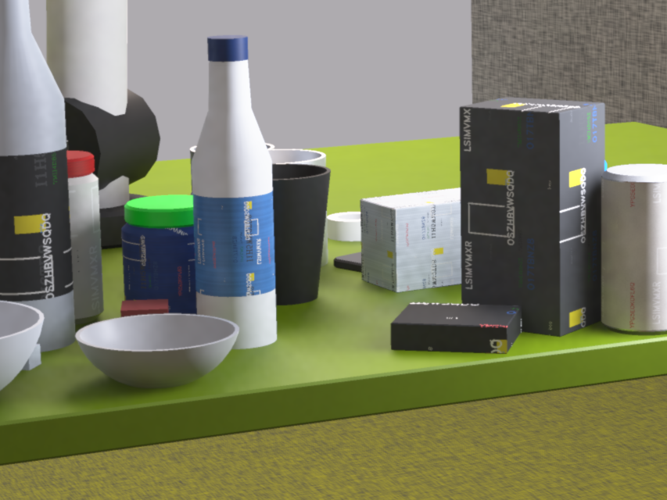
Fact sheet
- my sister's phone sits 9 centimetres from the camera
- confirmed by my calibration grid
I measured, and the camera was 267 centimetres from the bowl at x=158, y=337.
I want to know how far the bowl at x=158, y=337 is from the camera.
267 centimetres

